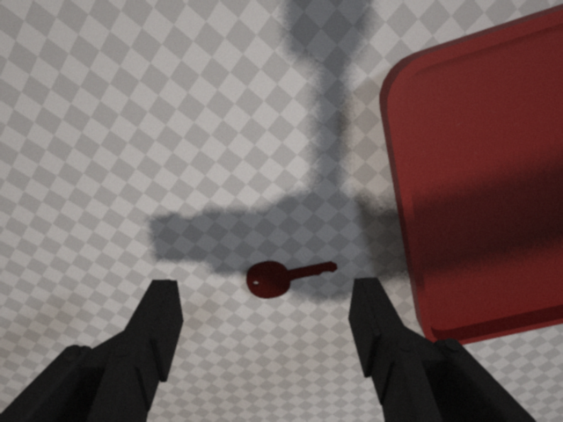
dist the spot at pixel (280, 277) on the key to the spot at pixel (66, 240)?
about 12 centimeters
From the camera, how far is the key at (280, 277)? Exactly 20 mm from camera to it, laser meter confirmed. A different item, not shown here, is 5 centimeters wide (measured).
20 mm can't be right. It looks like about 20 centimeters.
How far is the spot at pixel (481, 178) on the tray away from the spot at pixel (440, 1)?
about 9 centimeters
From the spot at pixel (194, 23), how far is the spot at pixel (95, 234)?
about 12 centimeters
